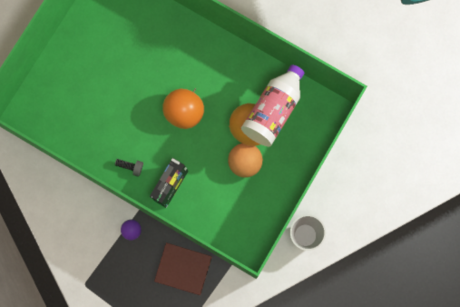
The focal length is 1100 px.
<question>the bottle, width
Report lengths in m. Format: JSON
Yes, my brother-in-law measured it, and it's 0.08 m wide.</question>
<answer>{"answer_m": 0.08}</answer>
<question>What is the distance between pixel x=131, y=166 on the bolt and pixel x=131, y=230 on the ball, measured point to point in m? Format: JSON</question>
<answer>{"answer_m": 0.16}</answer>
